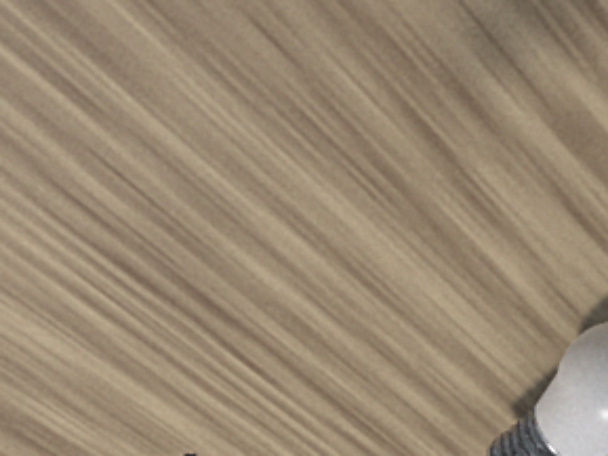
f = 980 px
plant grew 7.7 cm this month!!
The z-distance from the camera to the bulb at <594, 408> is 19.1 cm.
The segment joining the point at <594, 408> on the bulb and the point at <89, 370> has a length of 11.3 cm.
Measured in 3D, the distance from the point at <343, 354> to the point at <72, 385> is 6.3 cm.
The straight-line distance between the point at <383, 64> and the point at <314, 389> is 8.2 cm.
